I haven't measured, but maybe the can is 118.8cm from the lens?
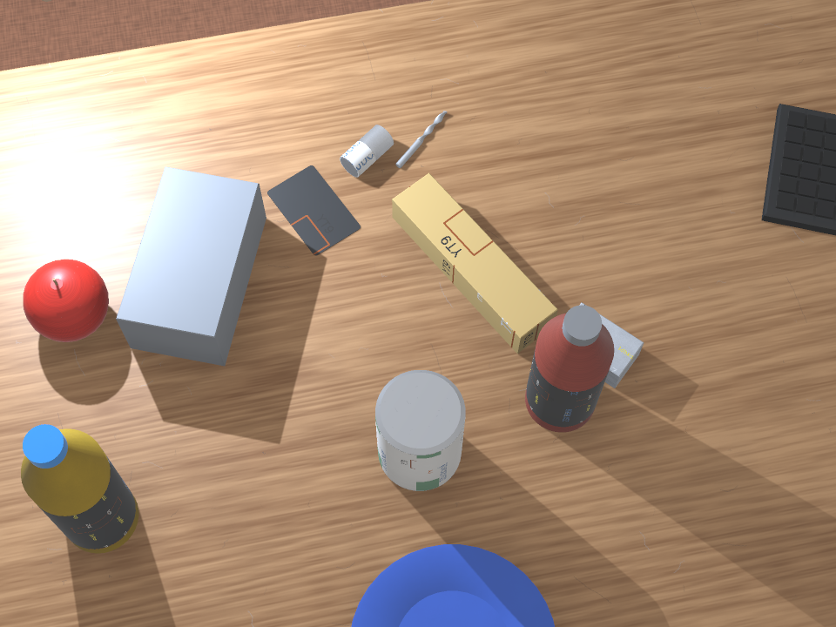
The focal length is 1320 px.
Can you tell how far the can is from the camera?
106.7cm.

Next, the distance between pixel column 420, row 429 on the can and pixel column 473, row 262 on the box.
20.6cm.

